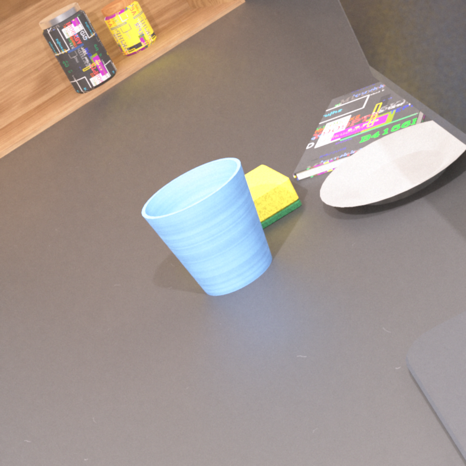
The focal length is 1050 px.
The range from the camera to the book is 1.043 meters.
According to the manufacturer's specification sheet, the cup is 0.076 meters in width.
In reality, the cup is 0.076 meters wide.
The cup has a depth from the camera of 0.826 meters.
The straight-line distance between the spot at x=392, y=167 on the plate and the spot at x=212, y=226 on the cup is 0.188 meters.
